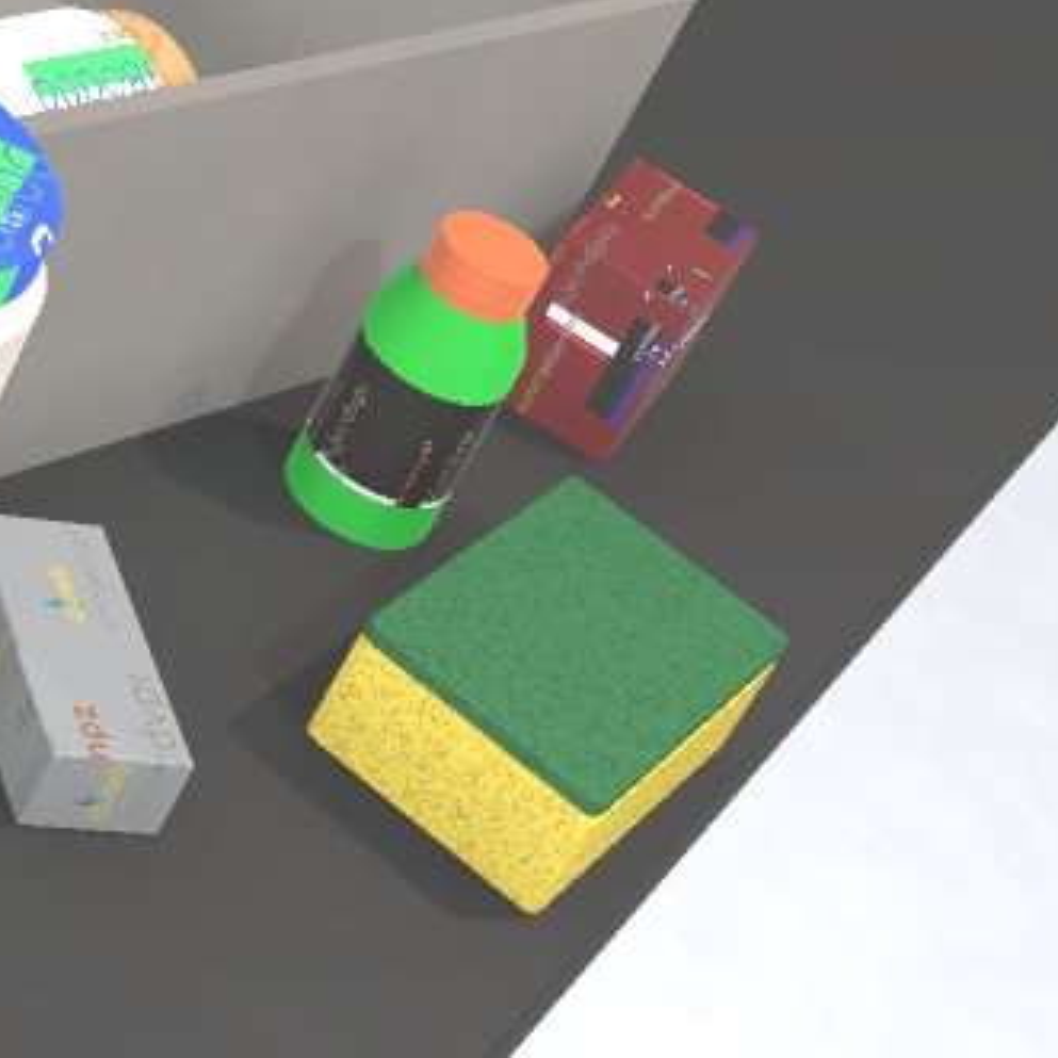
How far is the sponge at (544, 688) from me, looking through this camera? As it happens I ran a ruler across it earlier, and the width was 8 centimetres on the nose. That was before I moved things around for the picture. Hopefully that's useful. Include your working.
Actual span = 8.0 cm (your figure)
Opposite edges: (422, 583), (672, 787)
Apparent span = √((672 − 422)² + (787 − 583)²) = 323 px
Focal length ≈ 3520 px
Depth = focal length × actual span ÷ apparent span = 3520 × 8.0 ÷ 323 = 87.2 cm
